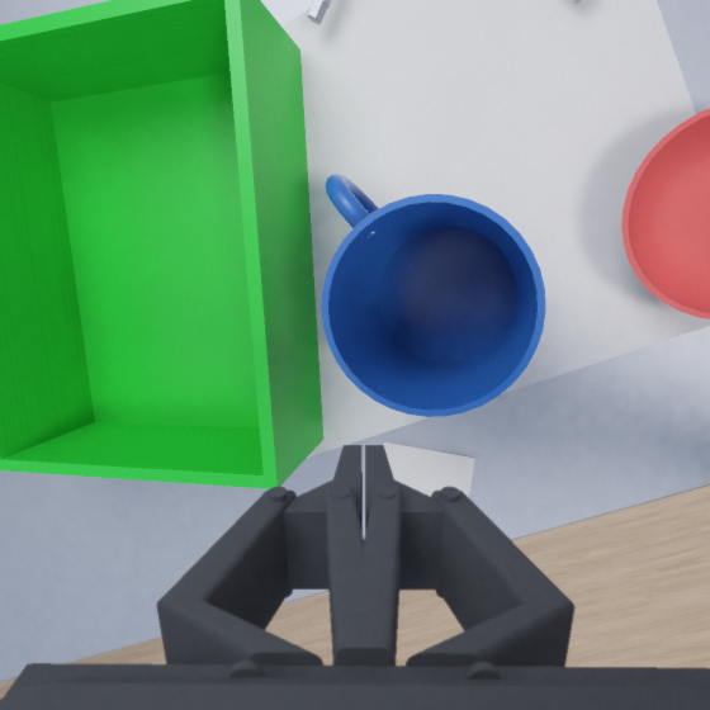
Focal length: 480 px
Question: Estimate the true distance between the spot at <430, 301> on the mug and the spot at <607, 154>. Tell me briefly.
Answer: 12.6 cm or so.

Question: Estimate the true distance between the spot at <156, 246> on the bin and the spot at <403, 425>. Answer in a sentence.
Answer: It's about 21.4 cm.

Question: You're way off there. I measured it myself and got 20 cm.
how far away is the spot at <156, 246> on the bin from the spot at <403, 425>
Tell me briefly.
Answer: Straight line: 20 cm.

